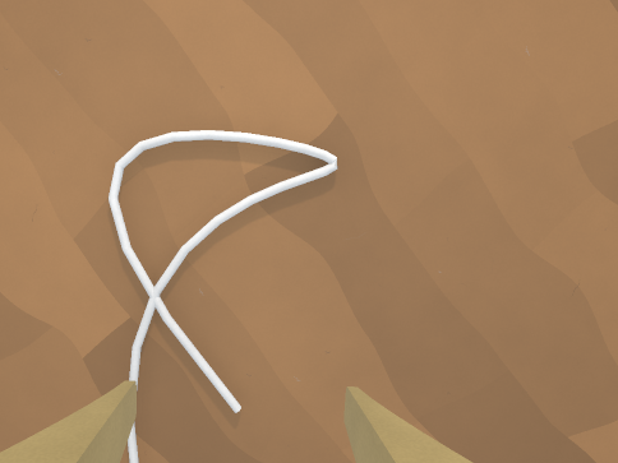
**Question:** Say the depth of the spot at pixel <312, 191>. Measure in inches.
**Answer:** 7.6 inches

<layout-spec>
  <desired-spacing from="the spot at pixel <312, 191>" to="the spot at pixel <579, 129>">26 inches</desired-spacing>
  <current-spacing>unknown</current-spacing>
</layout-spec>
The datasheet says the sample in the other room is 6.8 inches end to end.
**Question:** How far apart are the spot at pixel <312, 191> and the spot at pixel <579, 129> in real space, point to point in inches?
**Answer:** 4.6 inches

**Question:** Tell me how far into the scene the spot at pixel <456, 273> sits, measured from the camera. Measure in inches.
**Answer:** 8.1 inches

